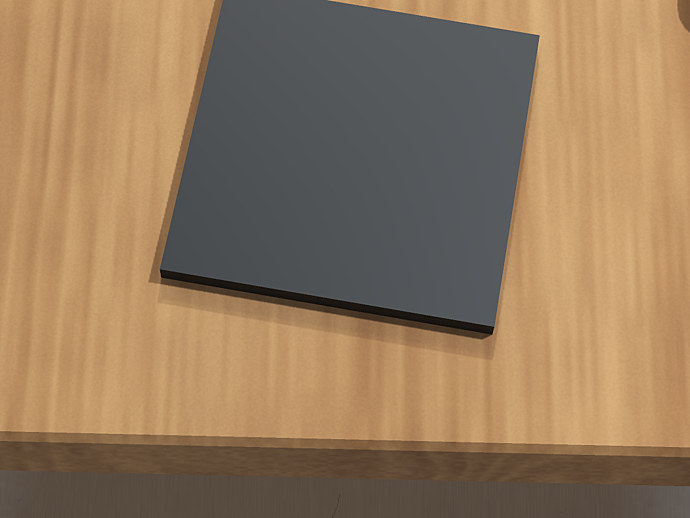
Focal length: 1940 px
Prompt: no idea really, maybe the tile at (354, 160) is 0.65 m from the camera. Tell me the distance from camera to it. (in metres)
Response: 0.519

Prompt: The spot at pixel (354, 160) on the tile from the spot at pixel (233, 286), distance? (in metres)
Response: 0.048

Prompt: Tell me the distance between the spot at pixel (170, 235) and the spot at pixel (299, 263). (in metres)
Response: 0.035

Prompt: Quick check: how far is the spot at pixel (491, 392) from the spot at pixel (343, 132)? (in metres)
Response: 0.082

